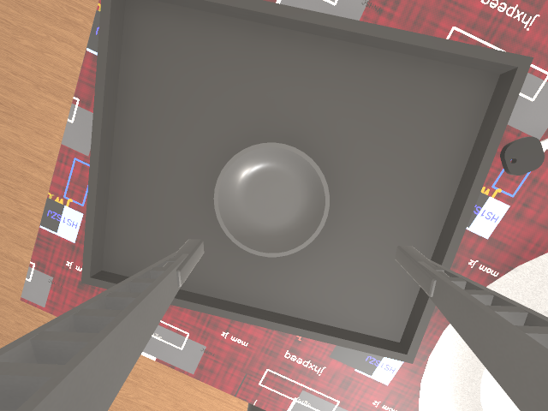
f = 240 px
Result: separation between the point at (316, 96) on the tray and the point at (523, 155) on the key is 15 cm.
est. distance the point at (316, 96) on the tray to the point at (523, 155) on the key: 15 cm
